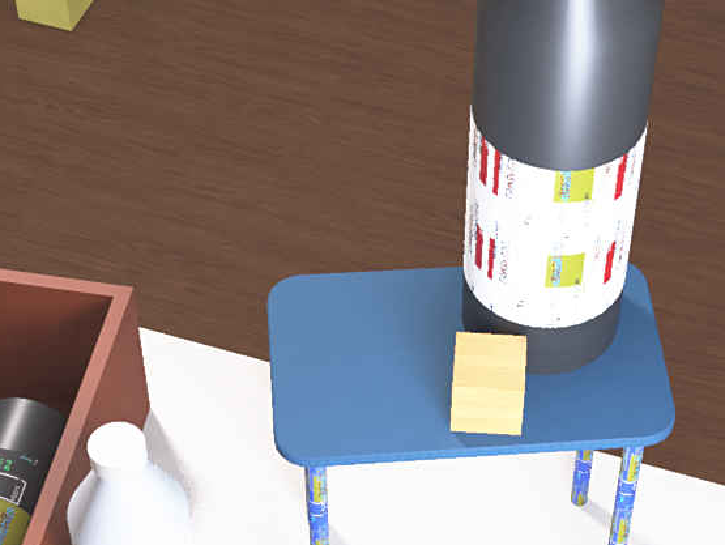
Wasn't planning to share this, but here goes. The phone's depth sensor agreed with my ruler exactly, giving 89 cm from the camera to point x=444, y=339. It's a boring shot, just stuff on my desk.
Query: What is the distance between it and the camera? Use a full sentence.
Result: Measured from the camera, point x=444, y=339 is 89 cm away.
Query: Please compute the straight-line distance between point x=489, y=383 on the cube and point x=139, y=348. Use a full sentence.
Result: Point x=489, y=383 on the cube and point x=139, y=348 are 28.5 cm apart.
